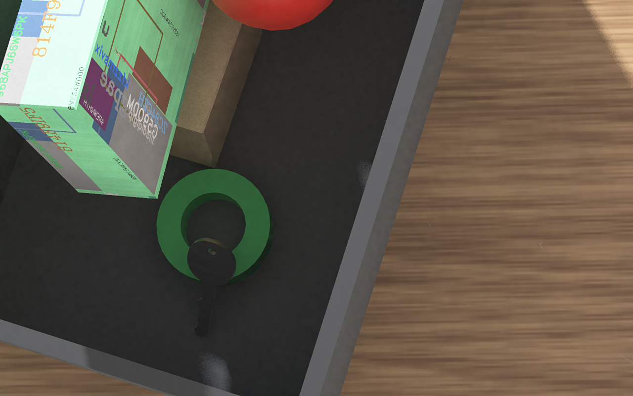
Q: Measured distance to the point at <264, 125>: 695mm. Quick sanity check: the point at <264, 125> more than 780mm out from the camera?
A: No.
